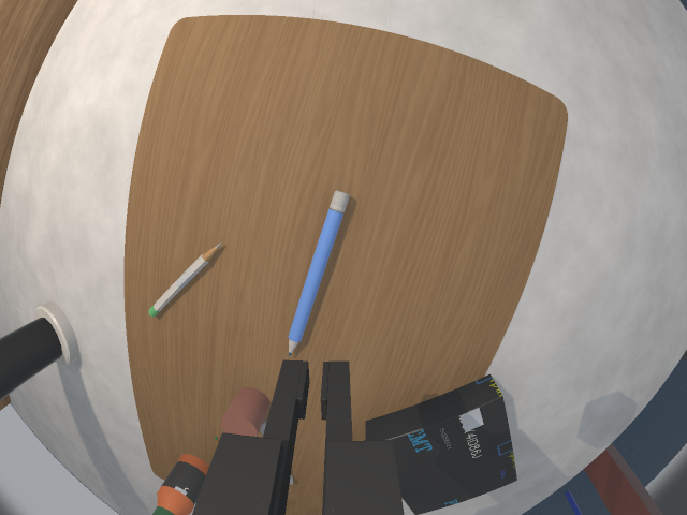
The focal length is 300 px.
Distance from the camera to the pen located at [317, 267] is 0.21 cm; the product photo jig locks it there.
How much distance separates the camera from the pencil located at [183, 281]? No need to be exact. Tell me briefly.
0.22 m, roughly.
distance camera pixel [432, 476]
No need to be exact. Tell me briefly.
It's roughly 0.22 m from the lens.
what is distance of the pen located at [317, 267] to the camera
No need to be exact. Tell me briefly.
That 0.21 cm doesn't fit this picture. I'd estimate 0.21 m.
